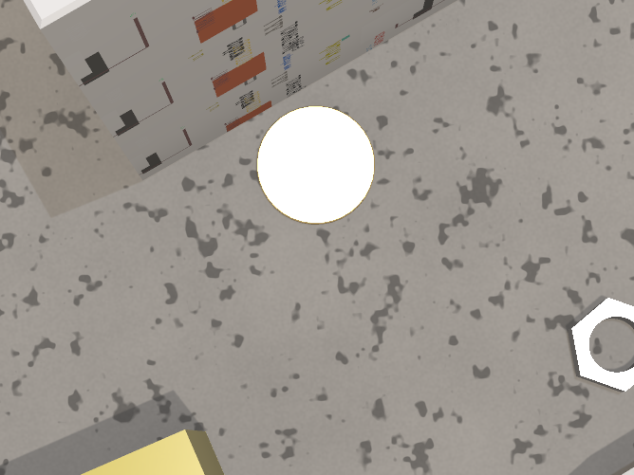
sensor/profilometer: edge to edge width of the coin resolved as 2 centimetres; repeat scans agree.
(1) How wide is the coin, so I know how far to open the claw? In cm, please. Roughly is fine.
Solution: 2 centimetres
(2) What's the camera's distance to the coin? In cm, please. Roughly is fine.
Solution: approximately 43 centimetres
